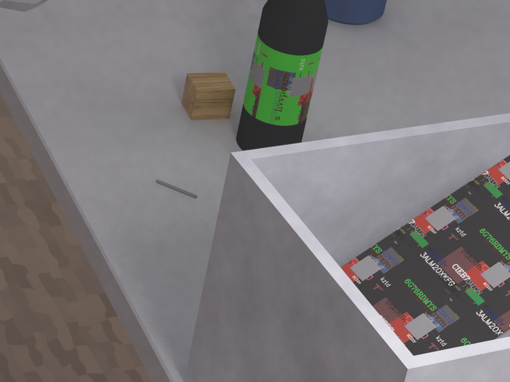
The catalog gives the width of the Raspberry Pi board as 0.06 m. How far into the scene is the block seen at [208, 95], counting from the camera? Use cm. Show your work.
Physical size ≈ 4.9 cm
Edges: (182, 97), (234, 95)
Size in pixels = √((234 - 182)² + (97 - 95)²) = 52 px
Focal length ≈ 2300 px
Distance = focal length · physical size / size in pixels = 2300 · 4.9 / 52 = 216.7 cm
